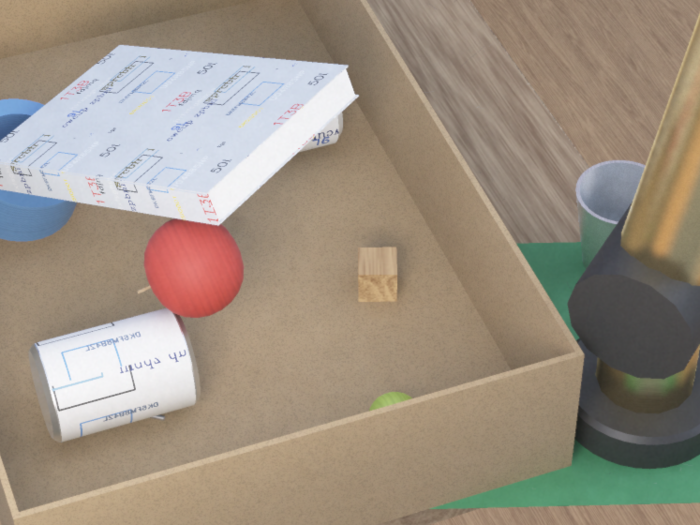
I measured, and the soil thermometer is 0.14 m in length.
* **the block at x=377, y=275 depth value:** 1.6 m
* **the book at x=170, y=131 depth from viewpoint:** 1.5 m
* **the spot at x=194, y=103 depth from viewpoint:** 1.5 m
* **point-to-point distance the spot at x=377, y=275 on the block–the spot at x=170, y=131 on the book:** 0.2 m
